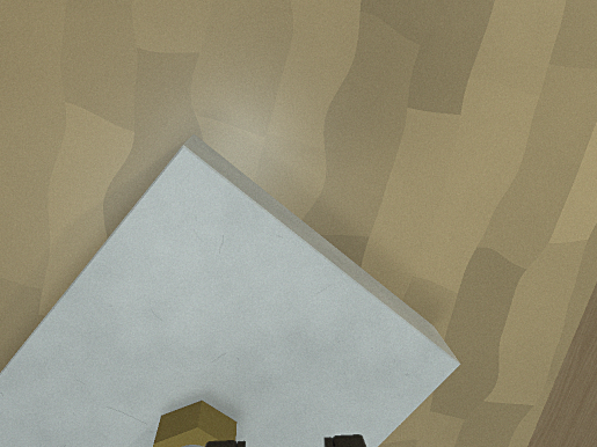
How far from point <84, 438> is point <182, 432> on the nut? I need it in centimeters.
6

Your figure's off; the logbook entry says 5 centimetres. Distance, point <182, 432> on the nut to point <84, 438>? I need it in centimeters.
5

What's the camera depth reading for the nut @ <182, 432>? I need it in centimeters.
20

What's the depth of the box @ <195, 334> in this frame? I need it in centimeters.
20

